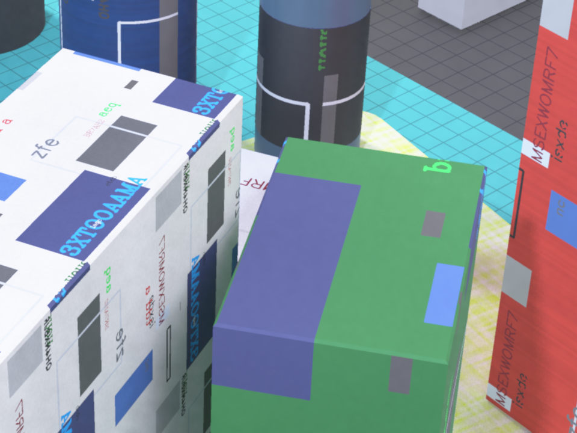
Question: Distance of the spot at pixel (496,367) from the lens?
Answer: 686 mm

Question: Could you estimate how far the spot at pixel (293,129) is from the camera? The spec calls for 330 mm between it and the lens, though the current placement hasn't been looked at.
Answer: 811 mm

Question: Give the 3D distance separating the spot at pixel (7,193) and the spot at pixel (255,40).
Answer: 514 mm

